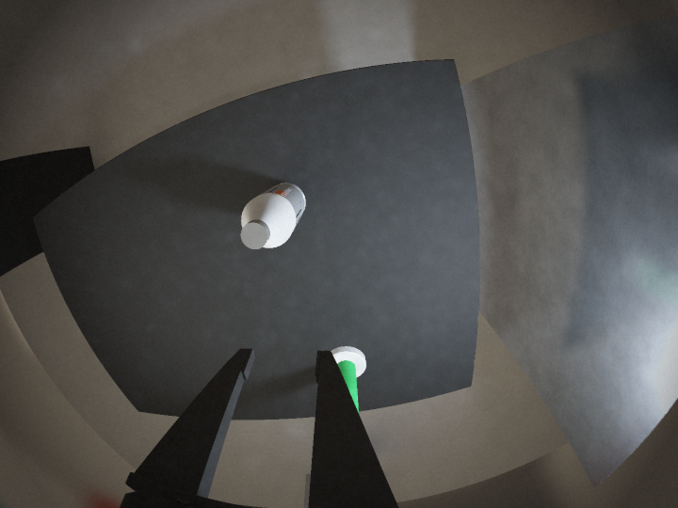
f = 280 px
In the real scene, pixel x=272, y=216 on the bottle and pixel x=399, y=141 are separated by 25.3 cm, point to point.
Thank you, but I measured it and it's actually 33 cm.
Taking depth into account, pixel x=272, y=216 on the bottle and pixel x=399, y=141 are 33 cm apart.
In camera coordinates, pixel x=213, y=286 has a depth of 67.5 cm.
